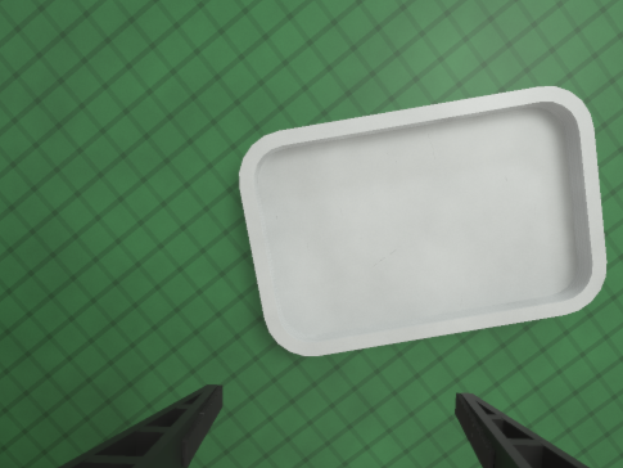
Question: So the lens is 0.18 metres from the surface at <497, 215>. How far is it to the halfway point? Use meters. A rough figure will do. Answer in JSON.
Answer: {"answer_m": 0.09}

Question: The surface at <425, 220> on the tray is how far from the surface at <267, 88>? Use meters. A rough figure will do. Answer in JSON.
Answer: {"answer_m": 0.08}

